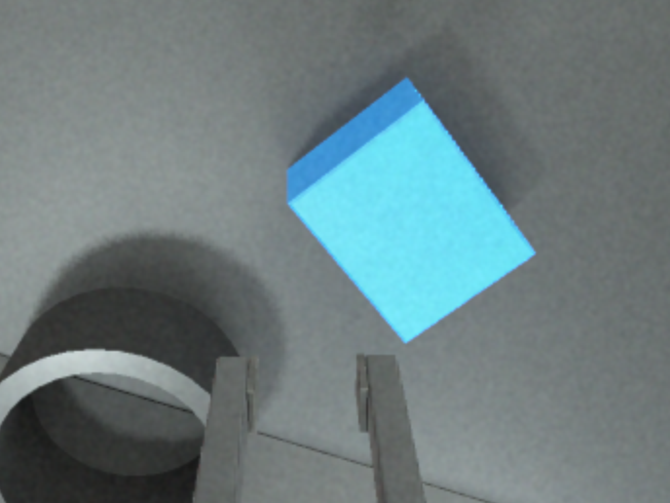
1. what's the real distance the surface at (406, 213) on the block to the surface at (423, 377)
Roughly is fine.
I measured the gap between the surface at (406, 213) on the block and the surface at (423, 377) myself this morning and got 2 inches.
2 inches
